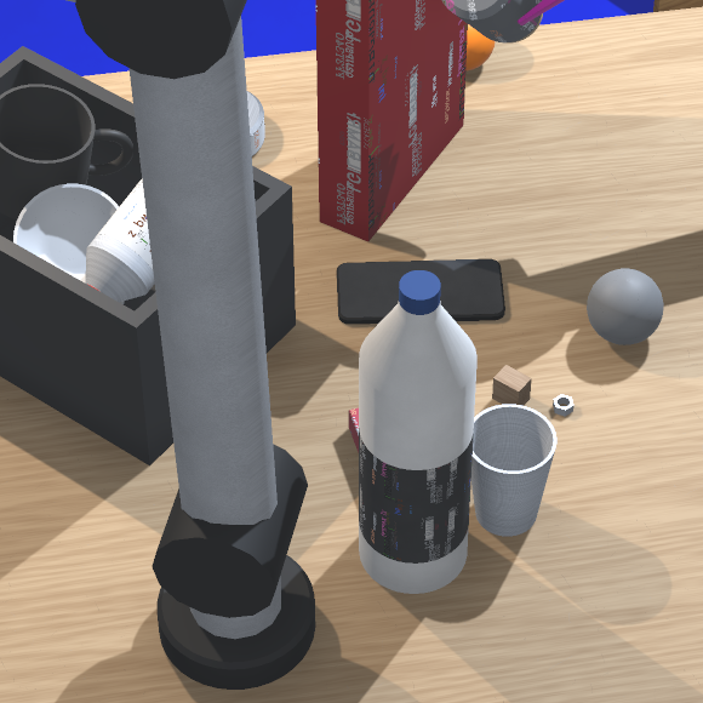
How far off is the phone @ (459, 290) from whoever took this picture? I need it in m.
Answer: about 2.17m
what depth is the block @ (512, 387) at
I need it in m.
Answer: about 2.07m
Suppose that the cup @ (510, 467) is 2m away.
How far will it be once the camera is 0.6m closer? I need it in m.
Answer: 1.4m
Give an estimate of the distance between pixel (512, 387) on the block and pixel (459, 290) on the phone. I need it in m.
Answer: about 0.14m
